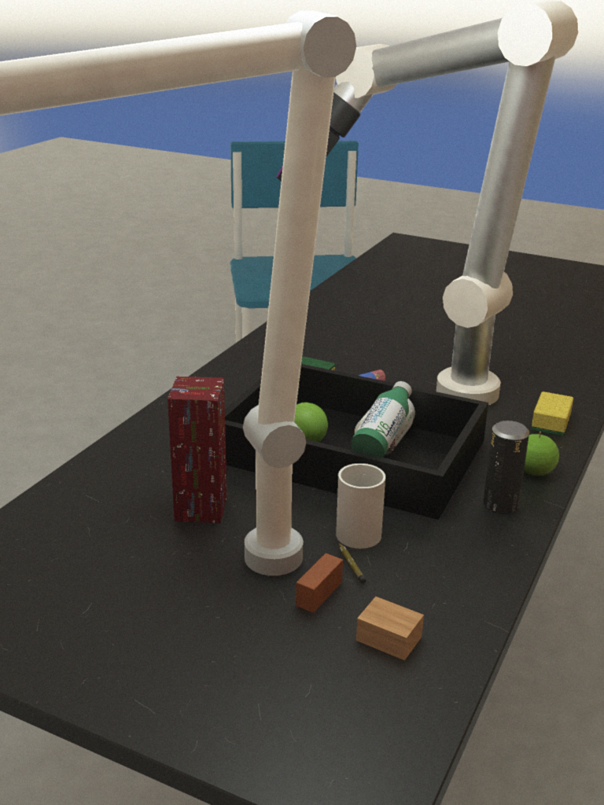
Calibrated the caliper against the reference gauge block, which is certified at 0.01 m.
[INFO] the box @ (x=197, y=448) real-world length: 0.21 m.
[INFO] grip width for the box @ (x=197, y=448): 0.08 m.
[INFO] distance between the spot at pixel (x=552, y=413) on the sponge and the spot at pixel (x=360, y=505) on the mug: 0.49 m.
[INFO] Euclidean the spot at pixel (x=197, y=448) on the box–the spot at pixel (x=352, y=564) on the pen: 0.27 m.
